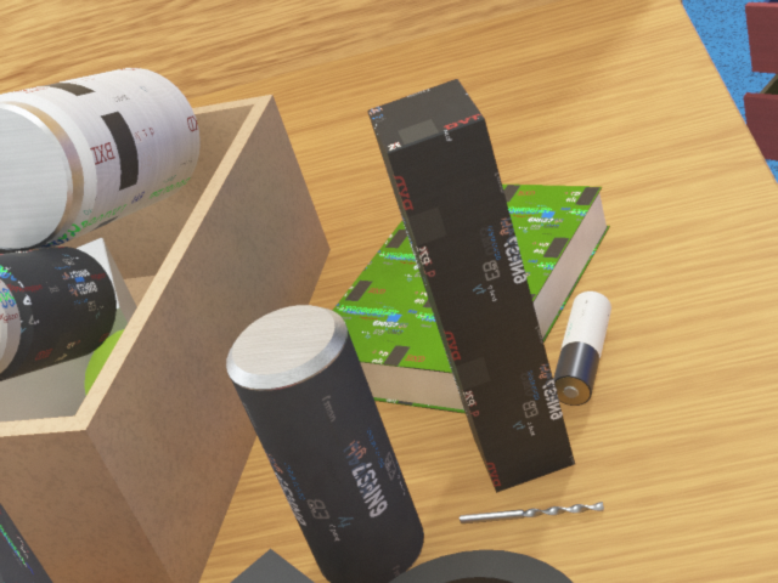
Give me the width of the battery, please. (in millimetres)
20 millimetres.
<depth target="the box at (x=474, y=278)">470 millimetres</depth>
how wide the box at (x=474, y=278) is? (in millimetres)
40 millimetres.
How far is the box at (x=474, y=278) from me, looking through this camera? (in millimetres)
470 millimetres.
